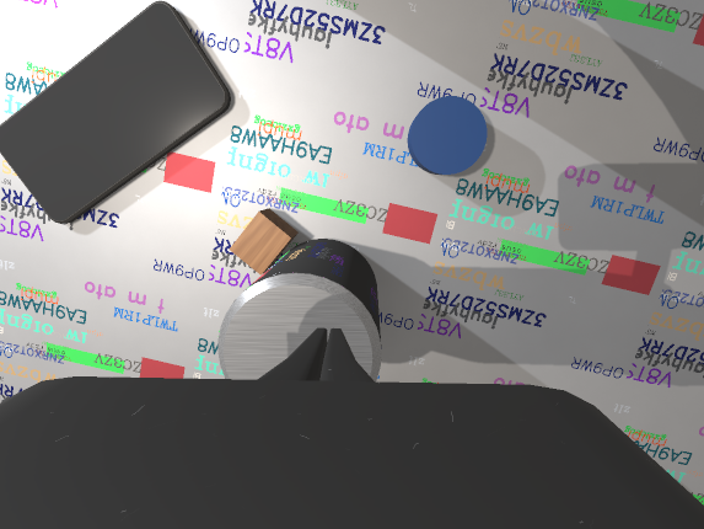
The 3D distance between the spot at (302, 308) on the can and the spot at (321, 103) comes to 5.9 inches.
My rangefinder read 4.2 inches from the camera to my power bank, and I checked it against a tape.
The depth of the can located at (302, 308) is 6.8 inches.
